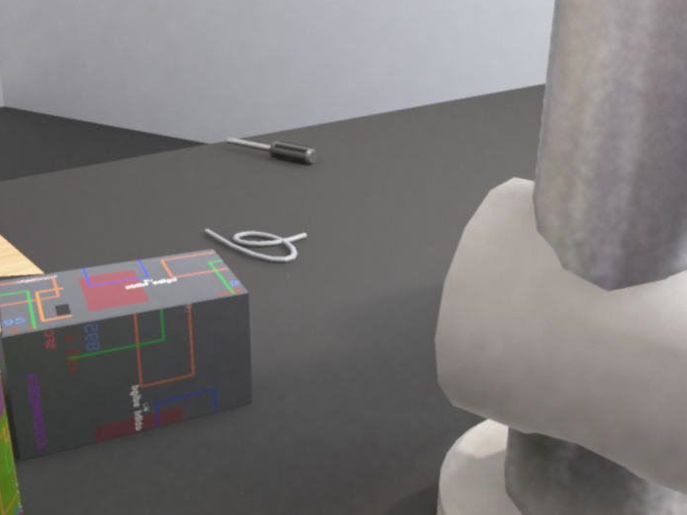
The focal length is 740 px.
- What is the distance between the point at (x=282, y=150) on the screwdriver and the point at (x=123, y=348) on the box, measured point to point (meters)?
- Looks like 0.564 m.
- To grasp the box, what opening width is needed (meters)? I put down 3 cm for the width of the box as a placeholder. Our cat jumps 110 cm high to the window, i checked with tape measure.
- 0.121 m wide.
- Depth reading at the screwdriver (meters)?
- Roughly 0.926 m.
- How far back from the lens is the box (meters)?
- It's roughly 0.383 m from the lens.
